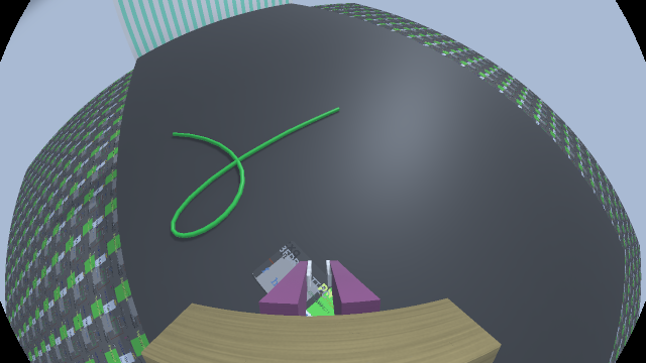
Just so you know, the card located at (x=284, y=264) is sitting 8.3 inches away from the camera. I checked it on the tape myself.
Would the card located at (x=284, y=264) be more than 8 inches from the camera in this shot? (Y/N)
Y
